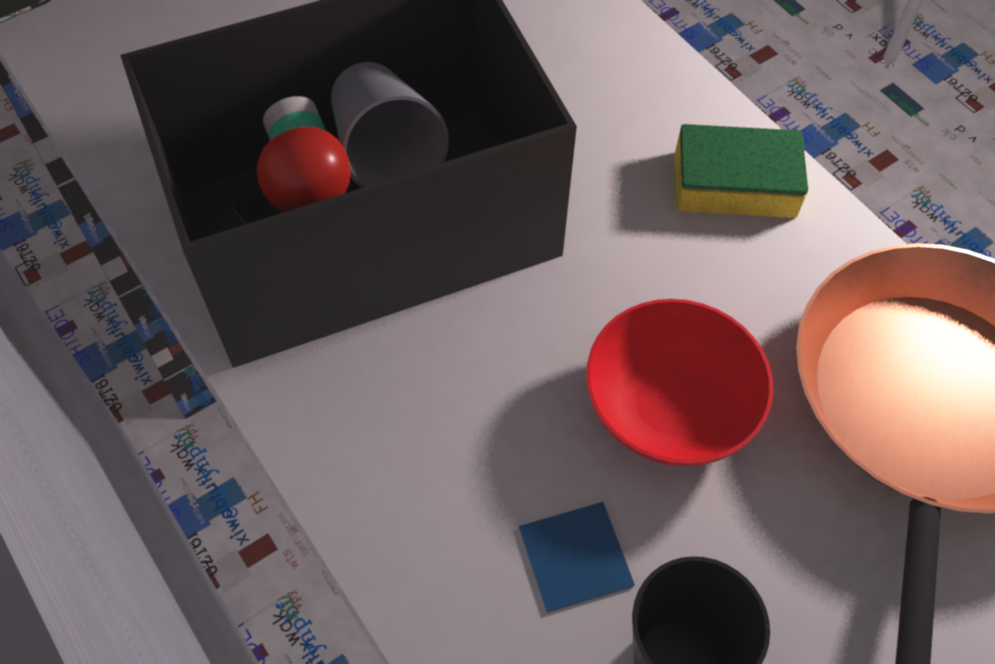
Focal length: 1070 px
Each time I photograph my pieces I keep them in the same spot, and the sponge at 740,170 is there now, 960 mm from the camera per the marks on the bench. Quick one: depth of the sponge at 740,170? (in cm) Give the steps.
Distance from the camera ≈ 96.0 cm (given)
No estimate is needed, so the answer is 96.0 cm.
